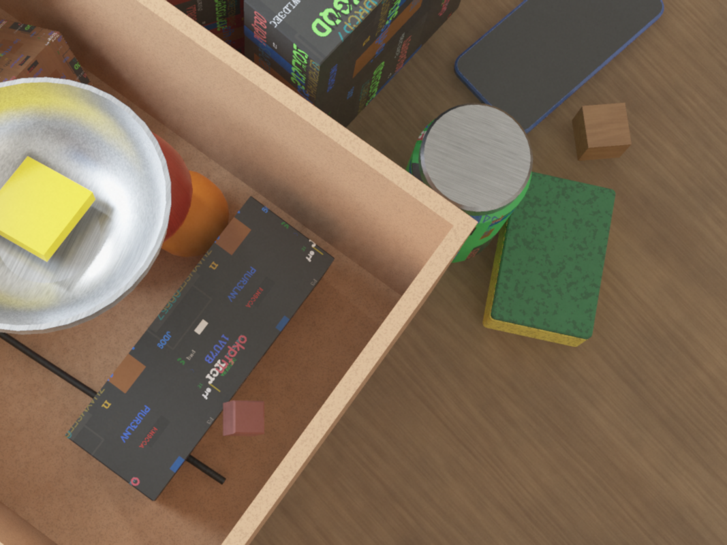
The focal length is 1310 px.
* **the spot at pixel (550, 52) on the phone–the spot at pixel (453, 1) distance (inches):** 3.4
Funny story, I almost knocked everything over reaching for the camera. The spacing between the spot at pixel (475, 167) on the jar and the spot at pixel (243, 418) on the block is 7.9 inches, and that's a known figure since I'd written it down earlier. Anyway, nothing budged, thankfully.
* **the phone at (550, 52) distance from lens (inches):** 36.3
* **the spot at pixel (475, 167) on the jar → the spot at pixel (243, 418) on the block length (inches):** 7.9
